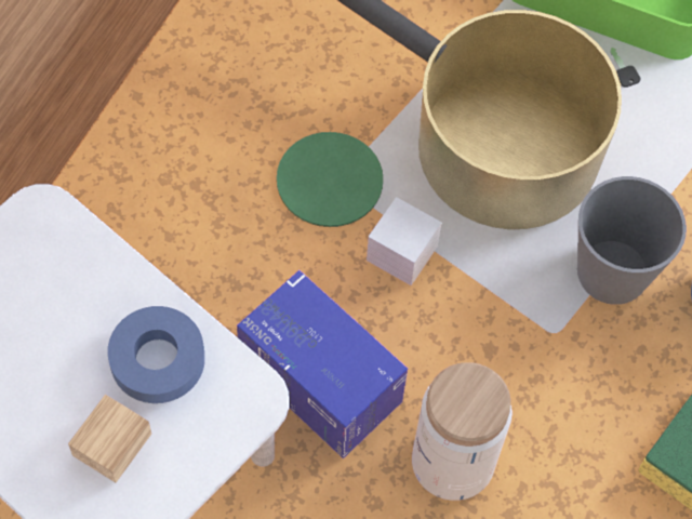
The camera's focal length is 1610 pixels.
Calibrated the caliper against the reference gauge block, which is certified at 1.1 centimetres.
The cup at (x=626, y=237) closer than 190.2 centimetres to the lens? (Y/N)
Y
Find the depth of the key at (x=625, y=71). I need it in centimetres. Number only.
149
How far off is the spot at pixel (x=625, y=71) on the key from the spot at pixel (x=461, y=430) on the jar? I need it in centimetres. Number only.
46.3
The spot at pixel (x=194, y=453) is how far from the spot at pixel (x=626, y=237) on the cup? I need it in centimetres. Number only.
45.3
